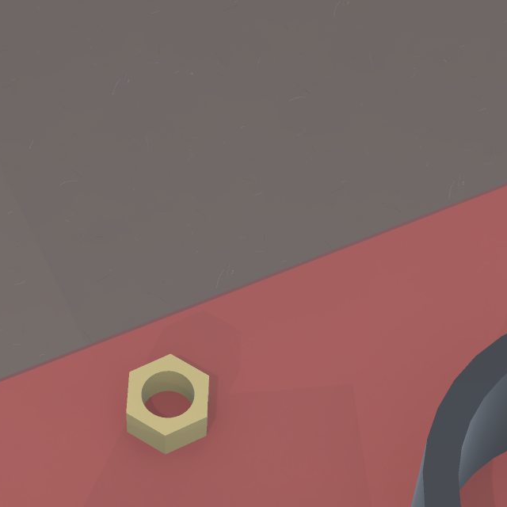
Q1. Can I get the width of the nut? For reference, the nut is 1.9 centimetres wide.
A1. 1.9 centimetres, as you mentioned.

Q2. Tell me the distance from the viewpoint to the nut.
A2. The depth is 46.1 centimetres.

